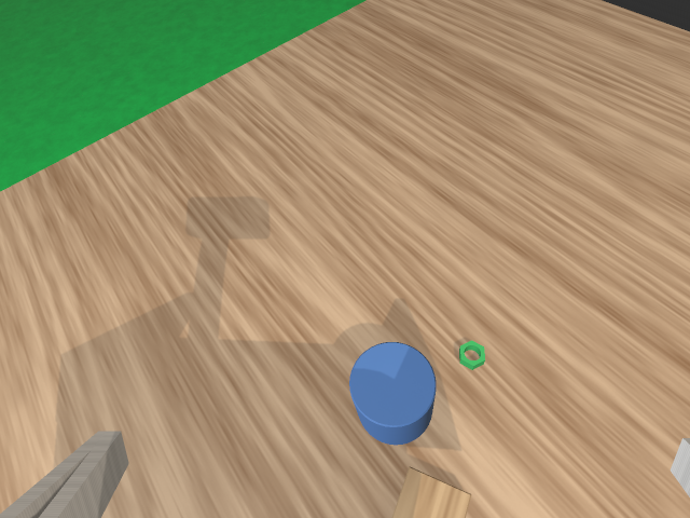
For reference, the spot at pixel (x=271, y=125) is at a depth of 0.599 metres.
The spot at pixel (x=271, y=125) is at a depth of 0.599 metres.
